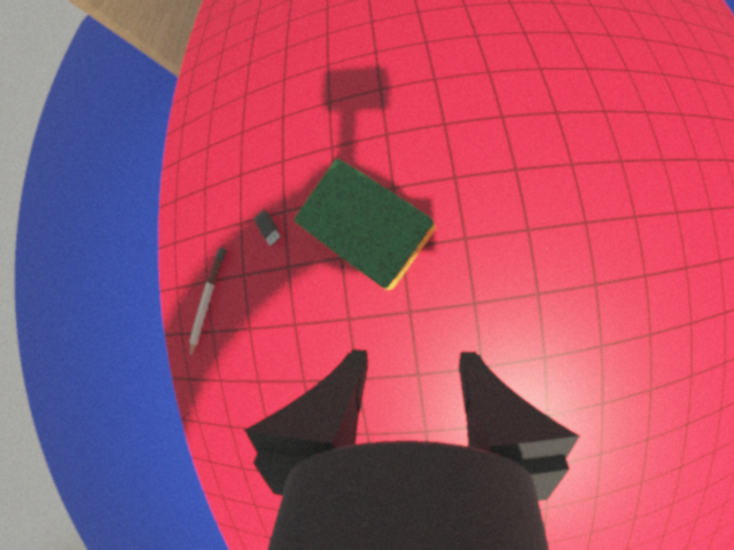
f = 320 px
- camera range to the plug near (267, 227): 30.4 cm
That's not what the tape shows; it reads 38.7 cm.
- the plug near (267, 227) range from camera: 38.7 cm
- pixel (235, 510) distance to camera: 41.3 cm
